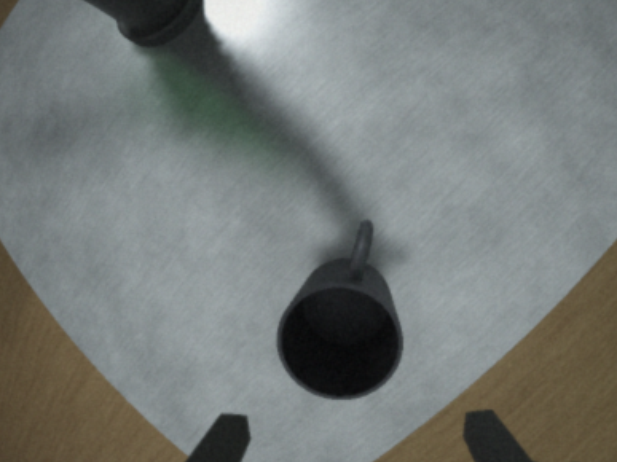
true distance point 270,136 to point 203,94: 7.7 cm.
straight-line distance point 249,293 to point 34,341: 171.9 cm.
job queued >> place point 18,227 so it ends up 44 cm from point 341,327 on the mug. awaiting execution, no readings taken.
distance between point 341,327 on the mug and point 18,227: 40.1 cm.
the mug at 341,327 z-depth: 30.7 cm.
